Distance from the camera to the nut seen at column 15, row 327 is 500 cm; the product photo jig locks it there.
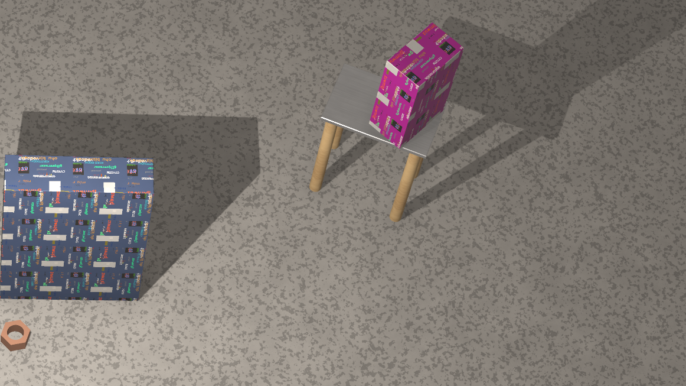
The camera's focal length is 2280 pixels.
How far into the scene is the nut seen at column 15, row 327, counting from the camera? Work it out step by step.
Distance from the camera = 500.0 cm (your figure)
There's nothing to calculate: the depth is 500.0 cm.
